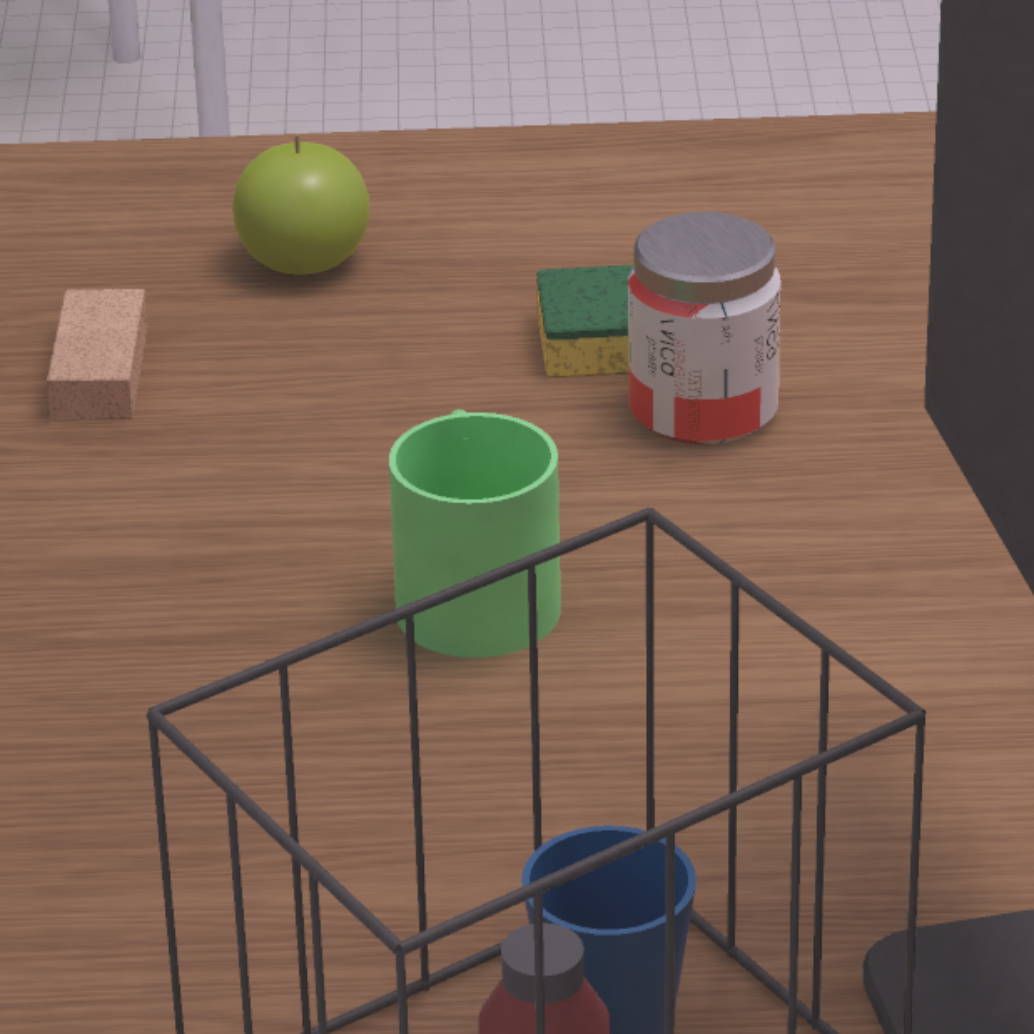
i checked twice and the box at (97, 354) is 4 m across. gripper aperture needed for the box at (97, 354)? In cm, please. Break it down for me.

4 m can't be right, so I'll go by the picture.
Distance ~ 195.8 cm
Endpoints: (52, 354), (142, 354)
Apparent size = 142 - 52 = 90 px
Focal length ~ 3930 px
Physical size = distance * apparent size / focal length = 195.8 * 90 / 3930 = 4.5 cm
